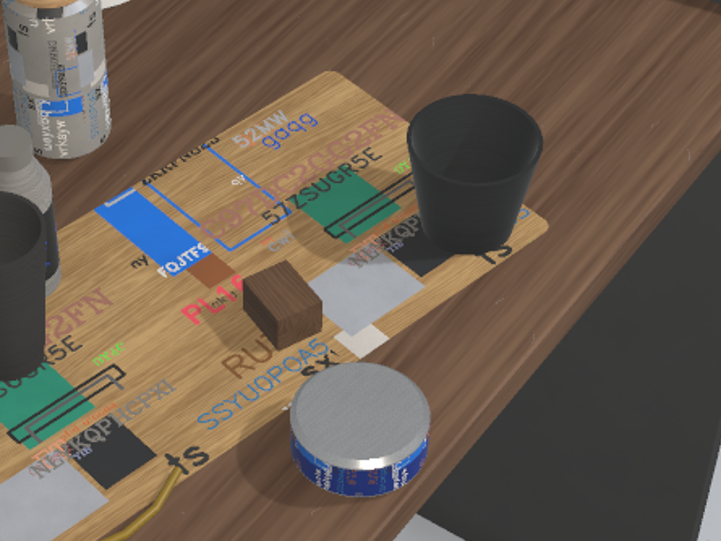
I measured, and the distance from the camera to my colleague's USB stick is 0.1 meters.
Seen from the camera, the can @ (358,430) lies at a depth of 1.25 meters.
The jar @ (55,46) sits 1.38 meters from the camera.
